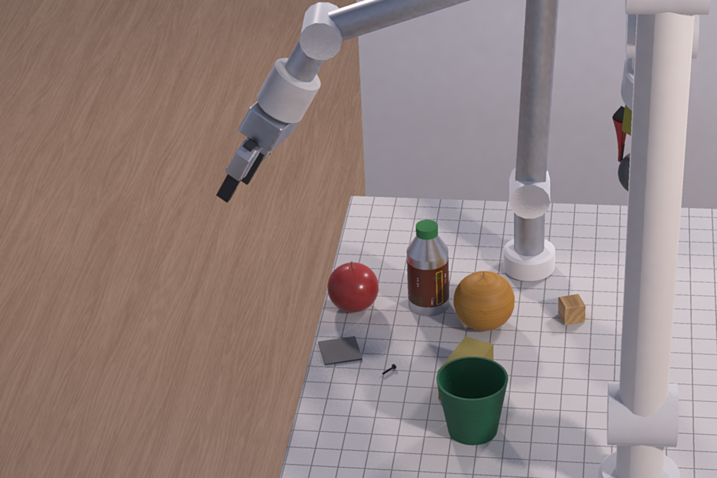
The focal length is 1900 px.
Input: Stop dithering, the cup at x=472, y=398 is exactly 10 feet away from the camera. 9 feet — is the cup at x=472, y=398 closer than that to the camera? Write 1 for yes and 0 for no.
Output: 0
